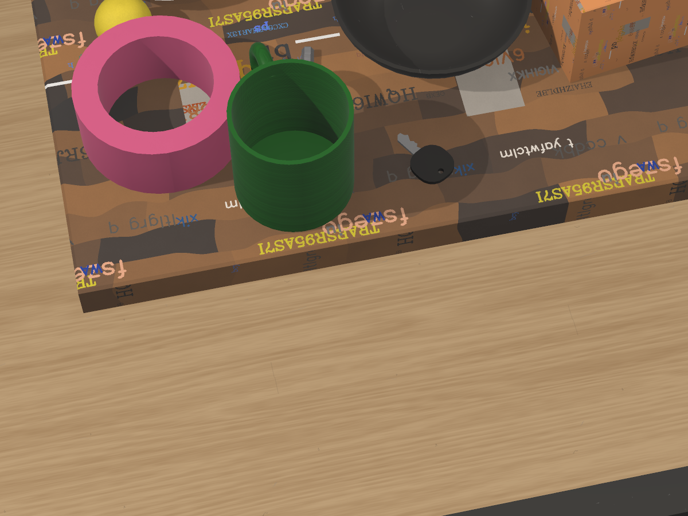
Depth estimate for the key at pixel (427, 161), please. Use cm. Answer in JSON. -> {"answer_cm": 123.5}
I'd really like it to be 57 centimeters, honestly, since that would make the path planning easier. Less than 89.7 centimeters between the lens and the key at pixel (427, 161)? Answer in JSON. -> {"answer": false}
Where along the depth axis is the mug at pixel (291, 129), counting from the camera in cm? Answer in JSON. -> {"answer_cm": 124.5}
